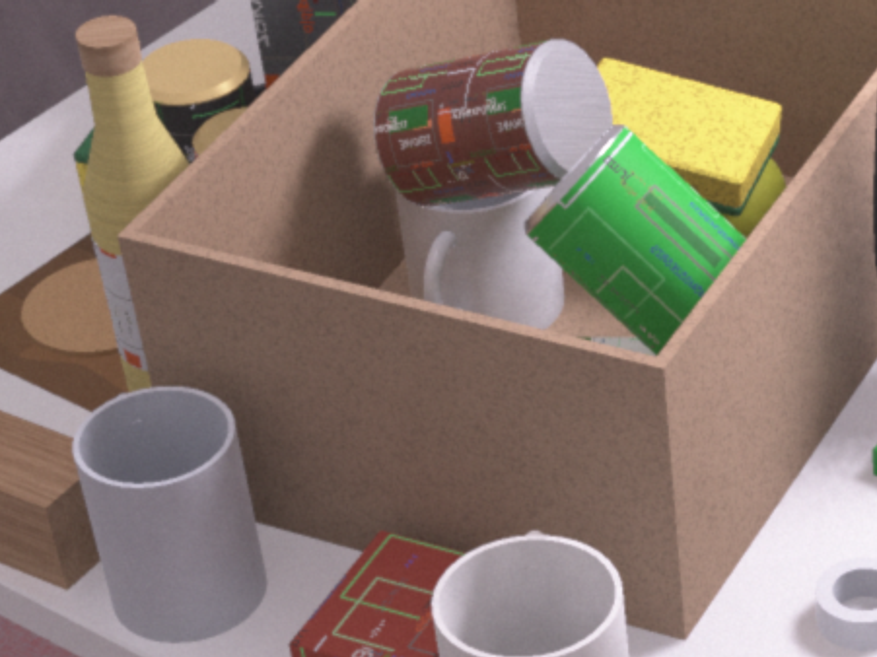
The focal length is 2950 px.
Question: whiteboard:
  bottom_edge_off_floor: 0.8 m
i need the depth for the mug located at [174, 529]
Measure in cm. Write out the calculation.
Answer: True size ≈ 12.9 cm
Edges: (143, 389), (198, 640)
Size in pixels = √((198 - 143)² + (640 - 389)²) = 257 px
Distance from the camera = focal length · true size / size in pixels = 2950 · 12.9 / 257 = 148.1 cm
